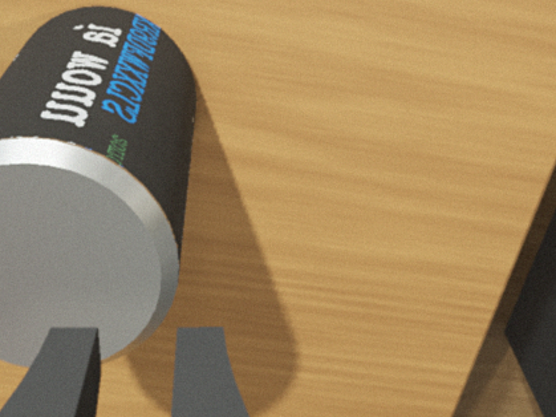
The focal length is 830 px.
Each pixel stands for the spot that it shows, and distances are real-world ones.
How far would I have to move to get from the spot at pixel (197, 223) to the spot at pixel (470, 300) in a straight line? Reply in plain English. Straight-line distance, the spot at pixel (197, 223) to the spot at pixel (470, 300): 12 cm.
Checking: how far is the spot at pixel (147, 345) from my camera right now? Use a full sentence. Relative to the camera, the spot at pixel (147, 345) sits at a depth of 35.6 cm.
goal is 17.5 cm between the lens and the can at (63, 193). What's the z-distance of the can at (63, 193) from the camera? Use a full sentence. The distance between the lens and the can at (63, 193) is 18.4 cm.
